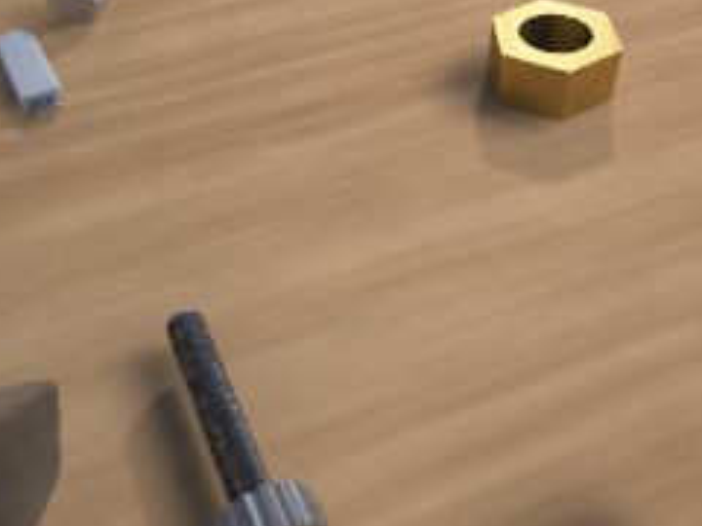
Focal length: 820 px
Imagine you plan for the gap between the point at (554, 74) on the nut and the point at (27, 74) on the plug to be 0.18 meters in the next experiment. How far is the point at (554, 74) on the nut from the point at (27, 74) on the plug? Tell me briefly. ~0.152 meters
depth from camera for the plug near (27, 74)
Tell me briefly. Estimated at 0.236 meters.
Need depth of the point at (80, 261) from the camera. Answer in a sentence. I'd estimate 0.194 meters.
